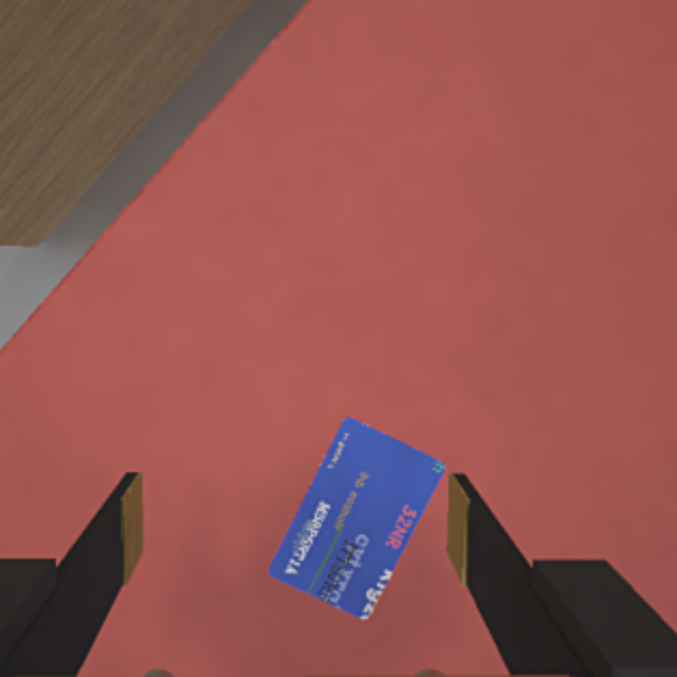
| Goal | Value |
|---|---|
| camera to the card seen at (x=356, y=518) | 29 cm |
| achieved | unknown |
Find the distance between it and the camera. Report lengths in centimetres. 27.2
